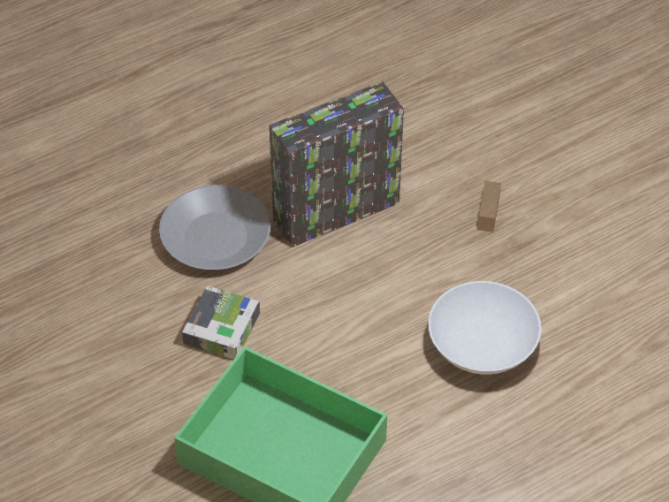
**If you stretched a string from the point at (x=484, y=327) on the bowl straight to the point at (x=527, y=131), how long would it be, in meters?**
0.38

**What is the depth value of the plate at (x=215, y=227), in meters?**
2.46

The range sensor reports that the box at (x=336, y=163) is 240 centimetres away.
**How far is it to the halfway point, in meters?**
1.2

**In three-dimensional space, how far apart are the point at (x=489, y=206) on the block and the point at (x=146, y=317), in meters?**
0.52

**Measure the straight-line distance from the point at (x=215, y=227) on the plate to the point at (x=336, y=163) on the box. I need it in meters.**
0.22

